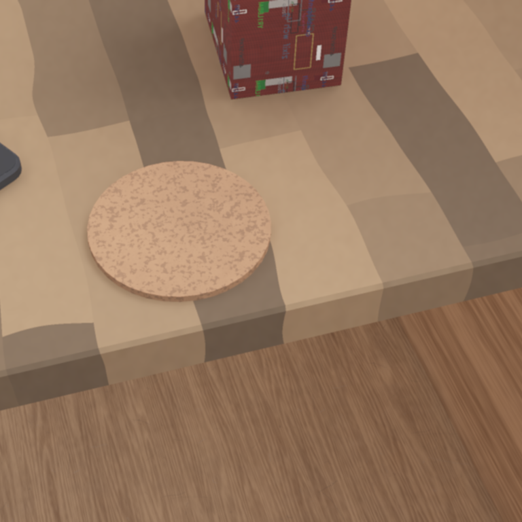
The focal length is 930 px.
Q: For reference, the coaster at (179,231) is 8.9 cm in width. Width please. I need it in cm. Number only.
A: 8.9
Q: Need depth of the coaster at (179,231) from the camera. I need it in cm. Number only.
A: 45.6
